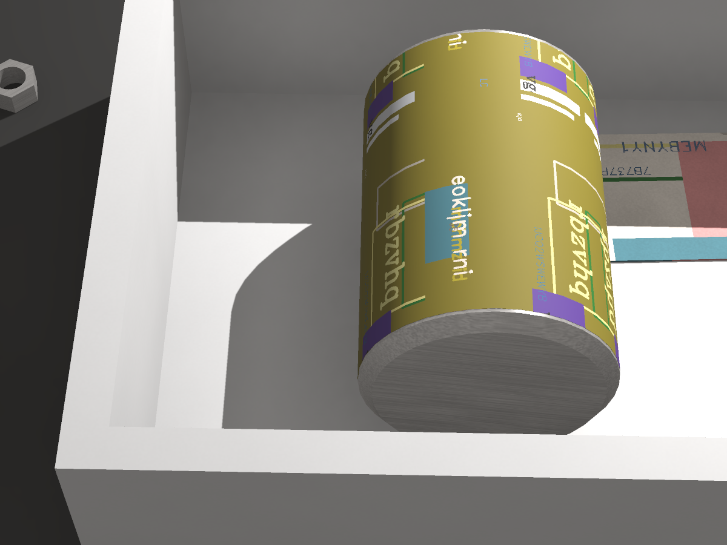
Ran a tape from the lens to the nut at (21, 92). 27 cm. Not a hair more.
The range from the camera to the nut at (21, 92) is 27 cm.
